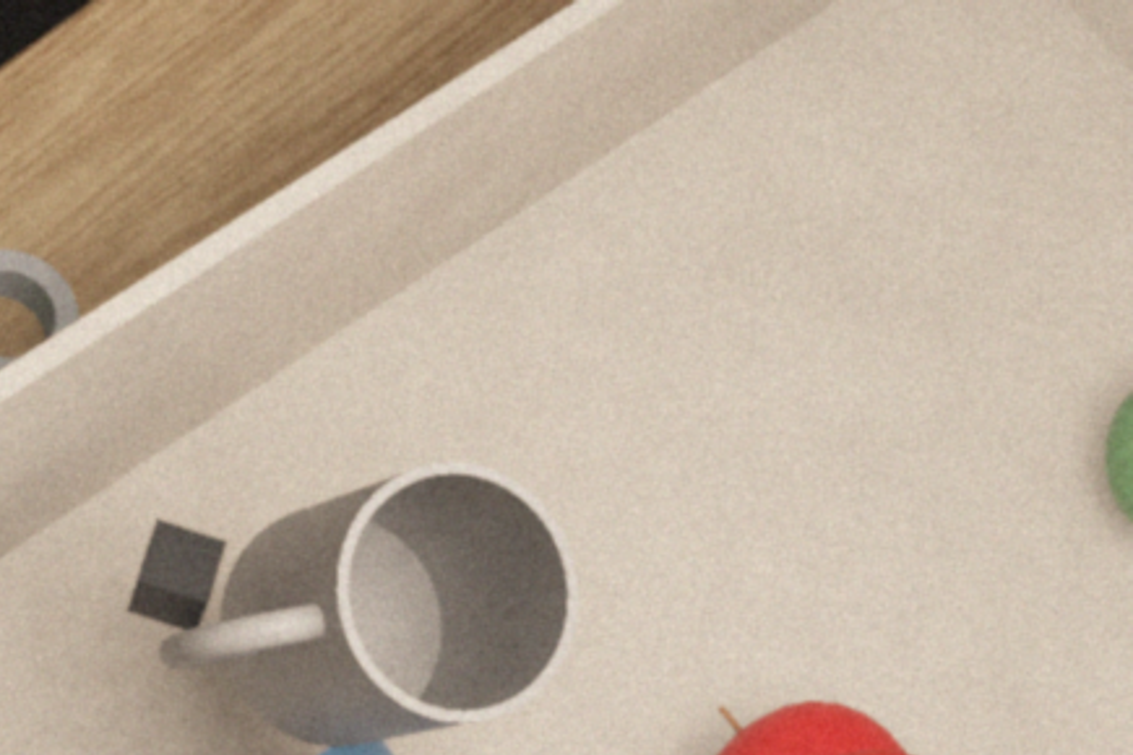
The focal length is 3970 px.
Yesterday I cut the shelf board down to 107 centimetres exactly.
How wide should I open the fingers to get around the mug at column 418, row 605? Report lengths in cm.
The width of the mug at column 418, row 605 is 7 centimetres.
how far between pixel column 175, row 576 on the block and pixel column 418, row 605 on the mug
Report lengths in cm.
From pixel column 175, row 576 on the block to pixel column 418, row 605 on the mug it is 10 centimetres.
